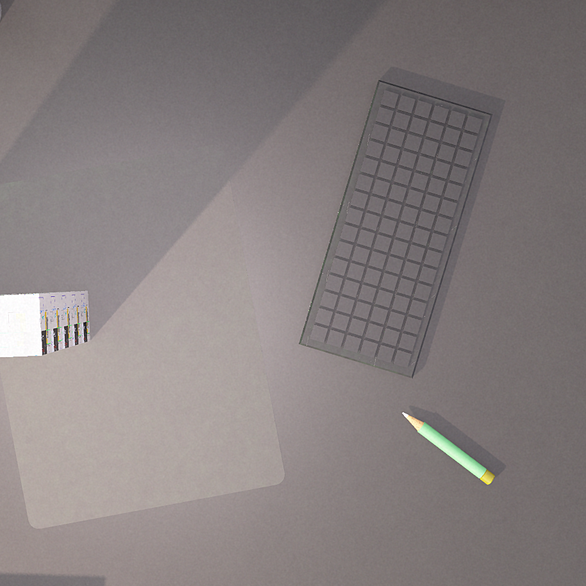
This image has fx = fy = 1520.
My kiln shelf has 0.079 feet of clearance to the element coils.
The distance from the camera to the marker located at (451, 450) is 5.4 feet.
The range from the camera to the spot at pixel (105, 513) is 5.5 feet.
